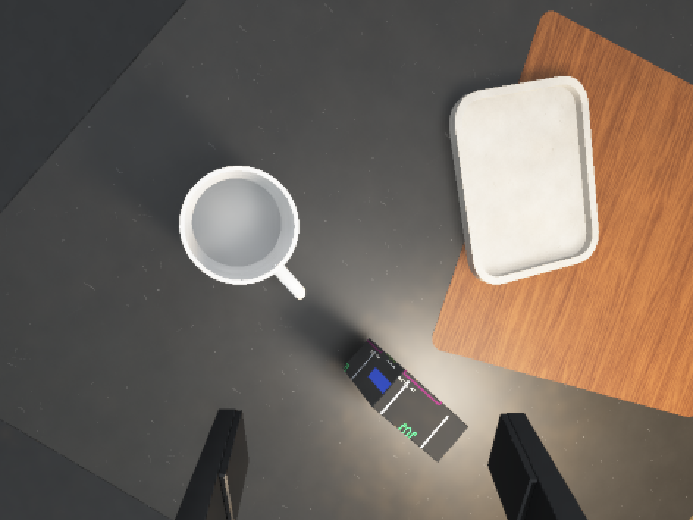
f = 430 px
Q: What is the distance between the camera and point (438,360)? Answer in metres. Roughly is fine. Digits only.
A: 0.45
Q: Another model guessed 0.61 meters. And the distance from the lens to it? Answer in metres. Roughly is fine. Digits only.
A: 0.45
